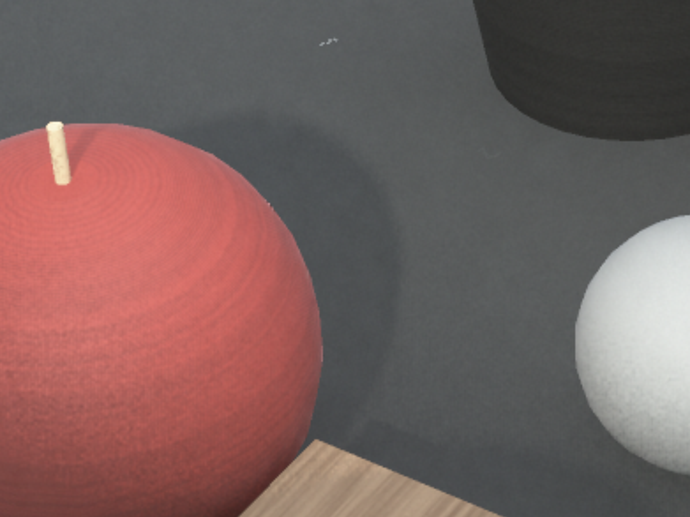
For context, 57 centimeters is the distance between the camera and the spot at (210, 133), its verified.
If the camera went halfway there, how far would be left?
28.5 centimeters.

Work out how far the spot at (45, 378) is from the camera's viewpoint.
43 centimeters.

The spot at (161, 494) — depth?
43.9 centimeters.

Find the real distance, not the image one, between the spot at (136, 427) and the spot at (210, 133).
14.7 centimeters.

